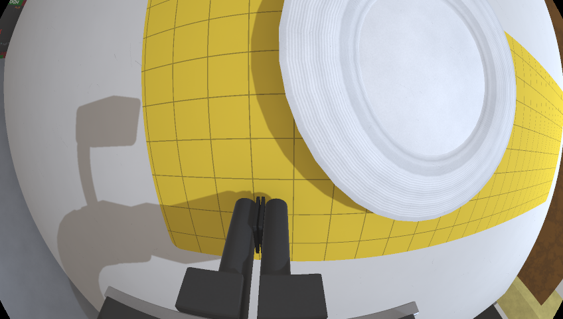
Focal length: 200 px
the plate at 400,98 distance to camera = 92 mm.
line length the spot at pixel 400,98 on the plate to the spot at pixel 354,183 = 55 mm.
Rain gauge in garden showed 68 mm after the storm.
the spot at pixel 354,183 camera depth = 97 mm.
